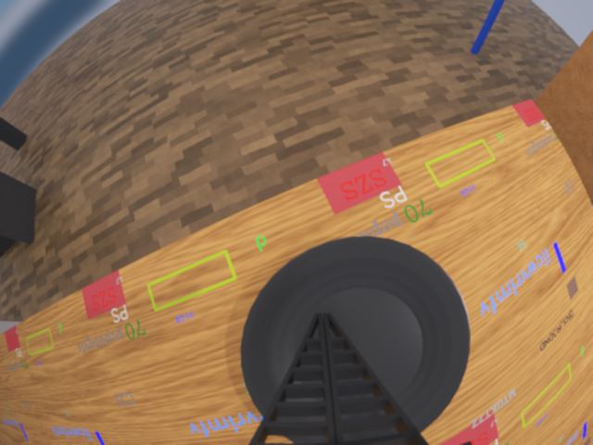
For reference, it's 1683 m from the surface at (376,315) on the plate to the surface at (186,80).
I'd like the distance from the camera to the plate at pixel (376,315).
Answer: 240 mm, roughly.
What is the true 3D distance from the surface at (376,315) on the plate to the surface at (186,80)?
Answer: That 1683 m doesn't fit this picture. I'd estimate 1683 mm.
